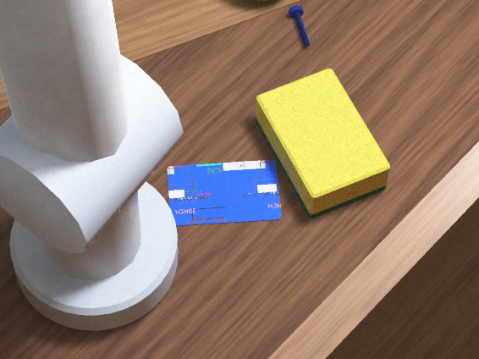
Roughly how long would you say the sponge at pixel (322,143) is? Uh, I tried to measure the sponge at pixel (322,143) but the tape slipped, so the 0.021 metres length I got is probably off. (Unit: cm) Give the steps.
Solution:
Depth ≈ 108.1 cm
Opposite edges: (289, 83), (355, 201)
Apparent span = √((355 − 289)² + (201 − 83)²) = 135 px
Focal length ≈ 1390 px
True span = depth × apparent span ÷ focal length = 108.1 × 135 ÷ 1390 = 10.5 cm
